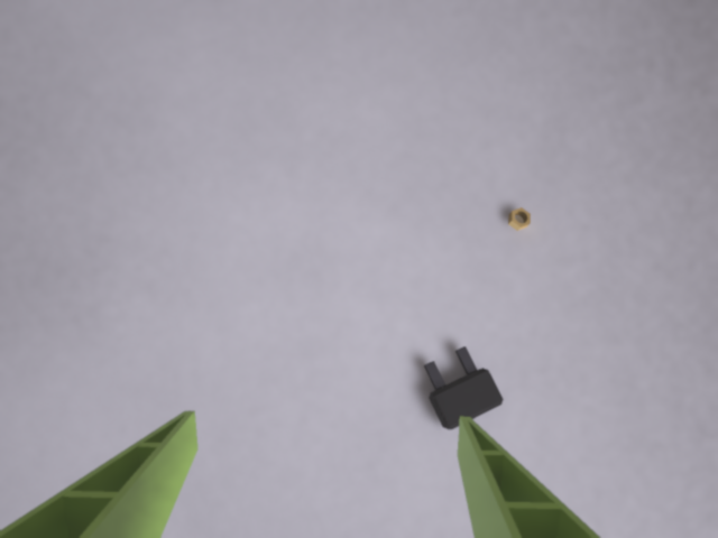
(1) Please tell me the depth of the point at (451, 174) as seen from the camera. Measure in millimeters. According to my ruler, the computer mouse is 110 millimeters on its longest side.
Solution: 358
